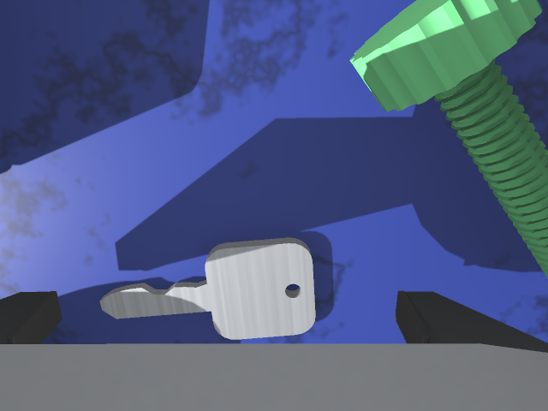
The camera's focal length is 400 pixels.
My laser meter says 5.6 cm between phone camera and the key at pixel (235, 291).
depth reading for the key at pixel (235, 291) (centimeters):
5.6
